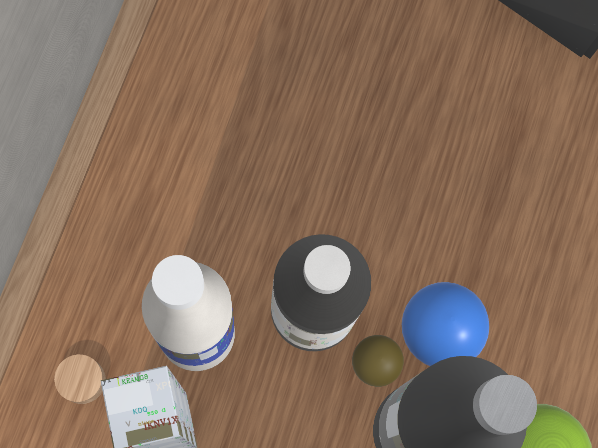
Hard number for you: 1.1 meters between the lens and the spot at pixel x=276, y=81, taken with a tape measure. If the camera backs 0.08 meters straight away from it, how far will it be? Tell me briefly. Going by the figure you gave, it's 1.18 meters.
